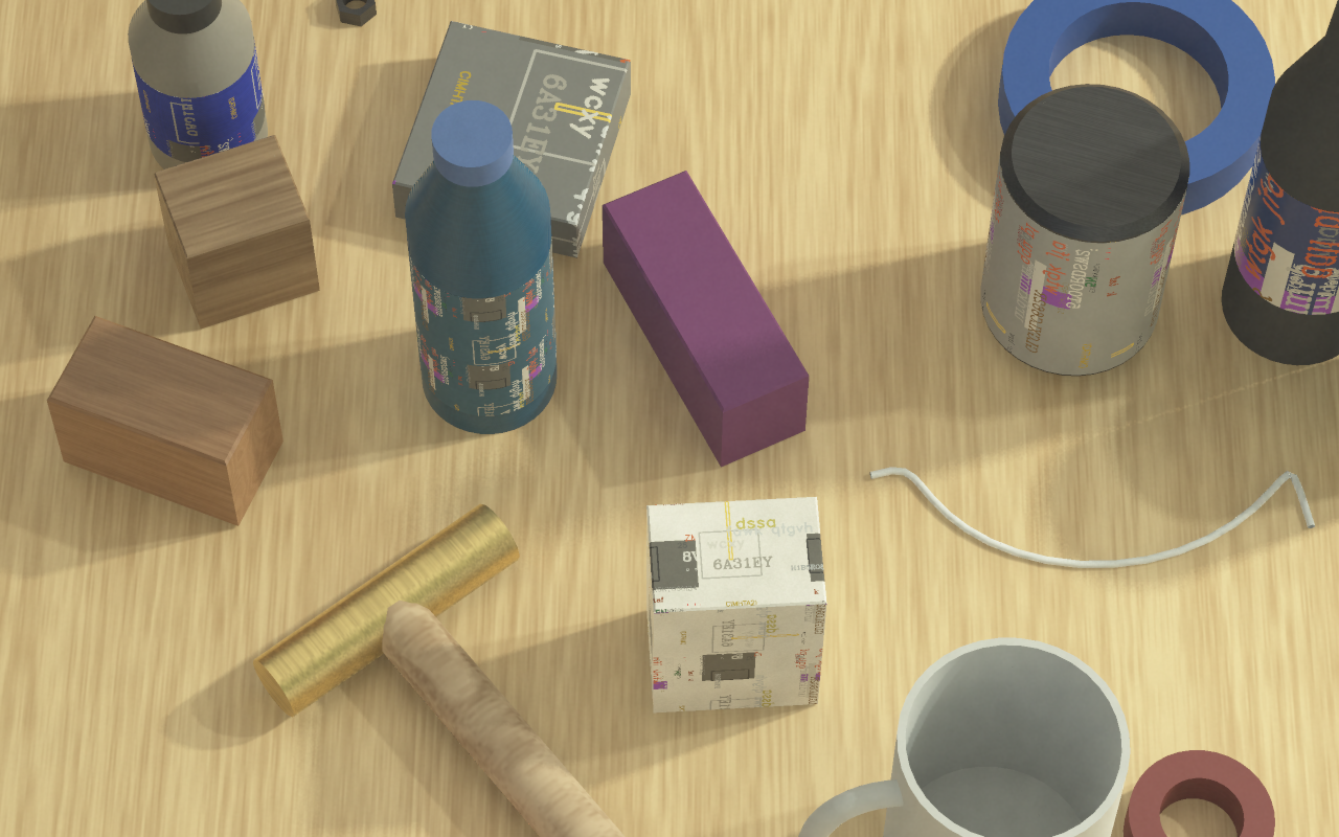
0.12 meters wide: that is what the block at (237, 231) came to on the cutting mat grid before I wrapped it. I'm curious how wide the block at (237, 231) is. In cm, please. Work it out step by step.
Actual span ≈ 12.0 cm (given)
So the width is 12.0 cm.
